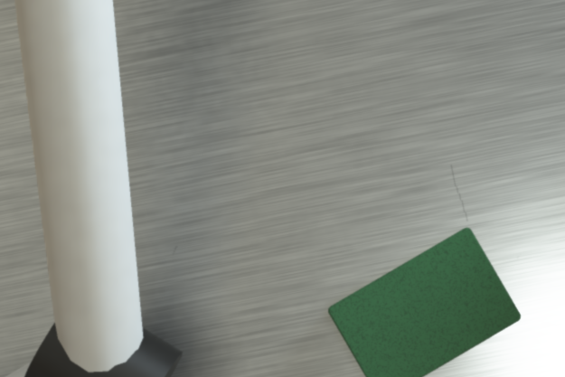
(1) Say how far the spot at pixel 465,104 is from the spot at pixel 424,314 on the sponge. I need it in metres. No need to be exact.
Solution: 0.13
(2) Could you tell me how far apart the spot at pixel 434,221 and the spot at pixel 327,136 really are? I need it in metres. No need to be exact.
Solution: 0.08
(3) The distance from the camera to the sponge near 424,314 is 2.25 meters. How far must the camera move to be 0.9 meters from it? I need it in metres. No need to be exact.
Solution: 1.35
